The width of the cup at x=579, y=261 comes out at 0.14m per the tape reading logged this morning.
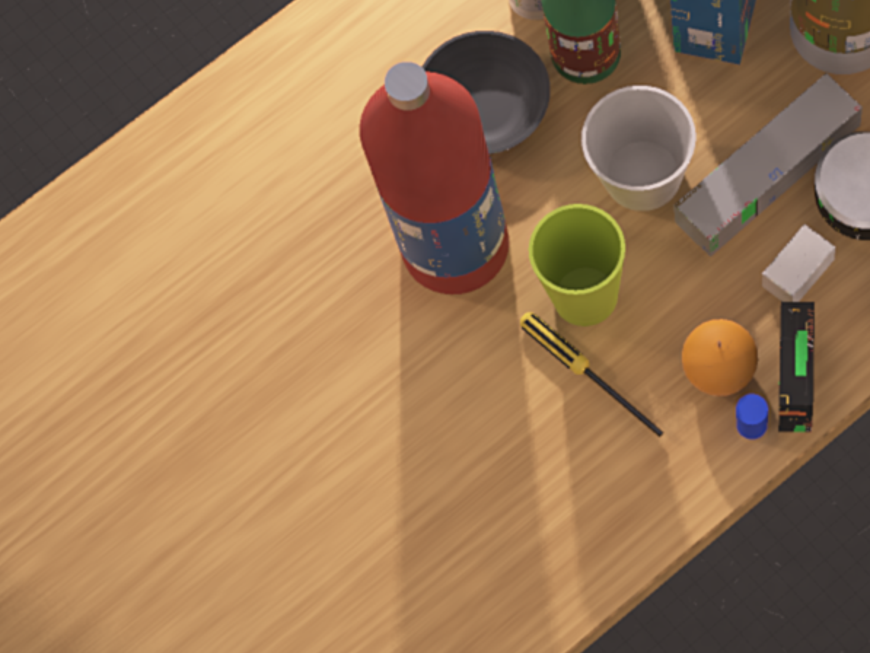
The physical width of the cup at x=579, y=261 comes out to 0.14m.
